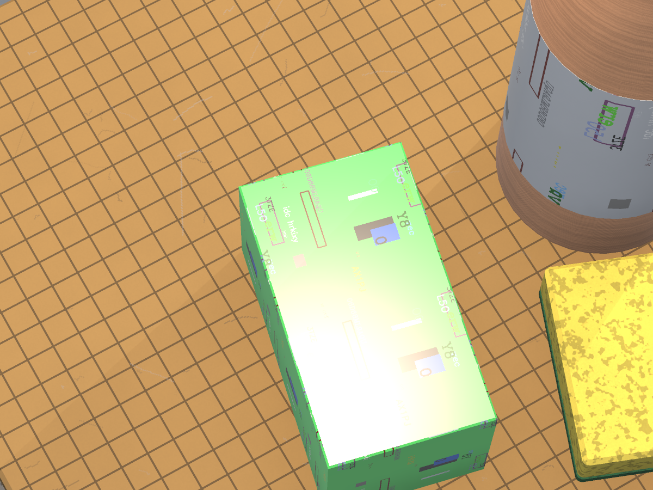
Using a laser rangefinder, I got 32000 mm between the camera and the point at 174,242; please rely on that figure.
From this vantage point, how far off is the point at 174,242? I think there's been a mix-up: it looks like 984 mm, not 32000 mm.
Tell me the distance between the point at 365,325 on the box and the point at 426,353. about 26 mm
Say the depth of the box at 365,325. about 896 mm
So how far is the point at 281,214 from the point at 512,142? about 106 mm
